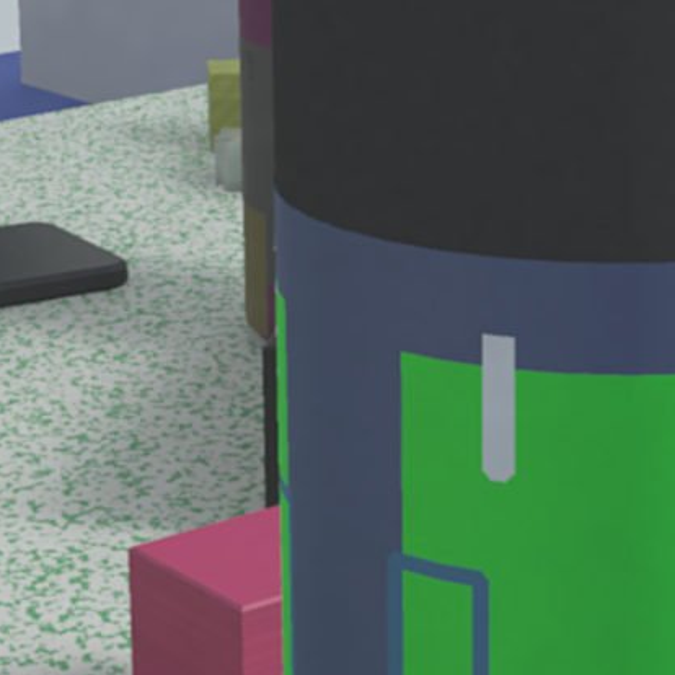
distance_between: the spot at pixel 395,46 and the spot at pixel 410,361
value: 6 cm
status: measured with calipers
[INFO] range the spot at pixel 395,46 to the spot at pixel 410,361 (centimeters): 6
